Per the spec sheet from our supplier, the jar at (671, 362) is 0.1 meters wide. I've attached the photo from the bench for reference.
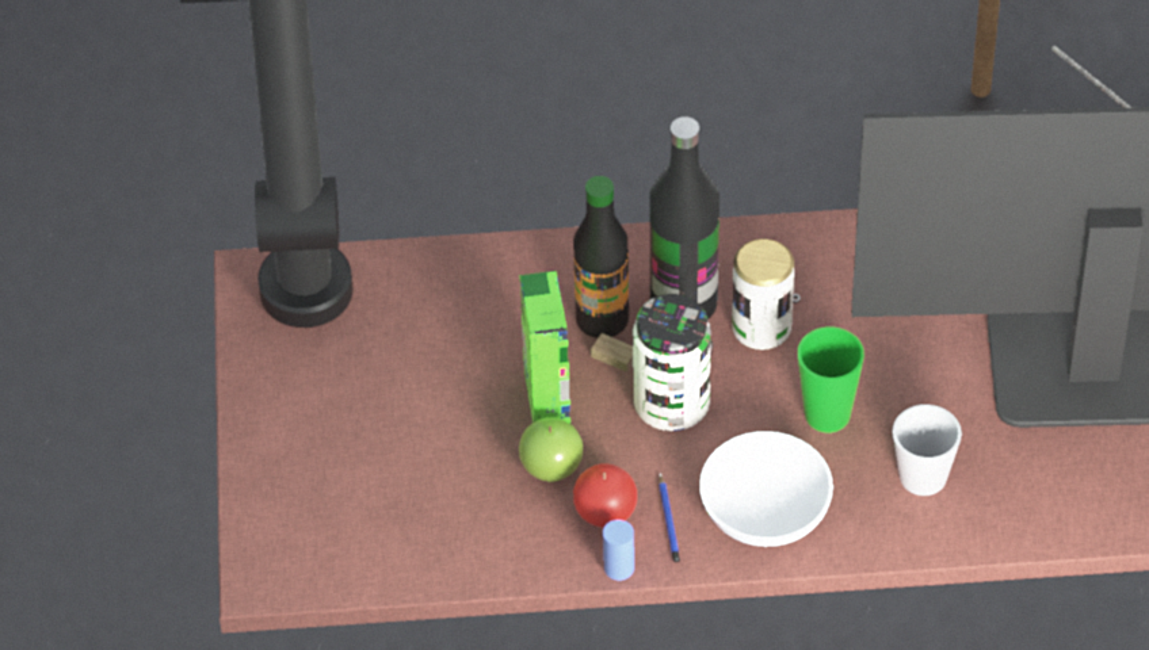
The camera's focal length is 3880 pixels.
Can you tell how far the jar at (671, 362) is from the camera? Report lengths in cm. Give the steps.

True size ≈ 10.0 cm (given)
Opposite edges: (634, 362), (709, 362)
Size in pixels = 709 - 634 = 75 px
Depth = focal length * true size / size in pixels = 3880 * 10.0 / 75 = 517.3 cm
